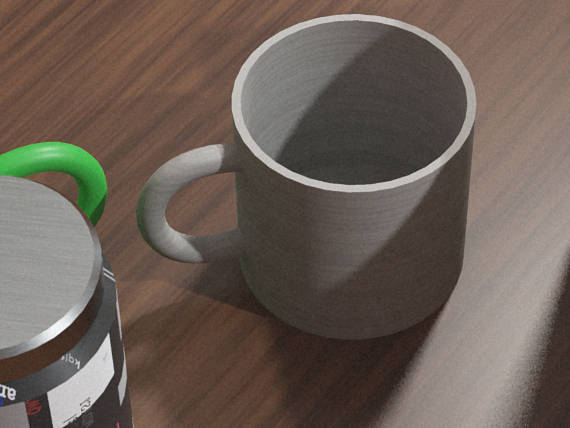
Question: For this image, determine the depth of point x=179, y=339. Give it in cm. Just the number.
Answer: 71.7

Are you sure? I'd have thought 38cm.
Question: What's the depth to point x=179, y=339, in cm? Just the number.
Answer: 71.7

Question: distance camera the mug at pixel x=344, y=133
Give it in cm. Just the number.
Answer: 75.1

